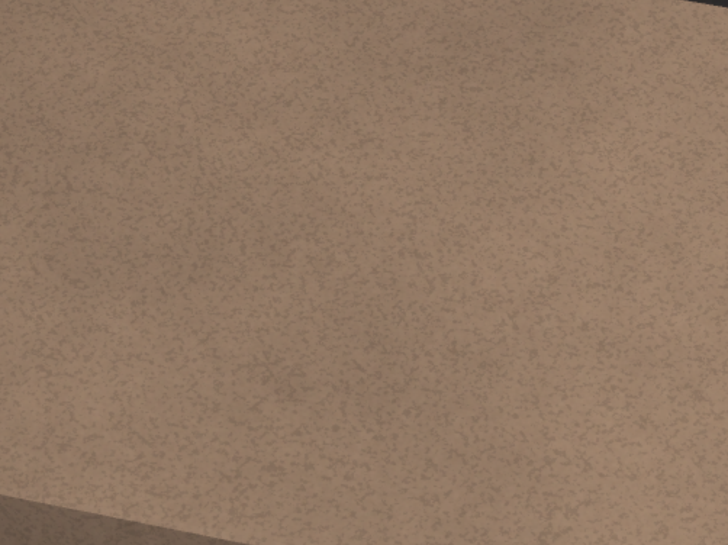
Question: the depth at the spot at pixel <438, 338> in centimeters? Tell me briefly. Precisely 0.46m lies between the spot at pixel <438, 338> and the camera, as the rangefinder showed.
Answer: According to the information above, 46 centimetres.

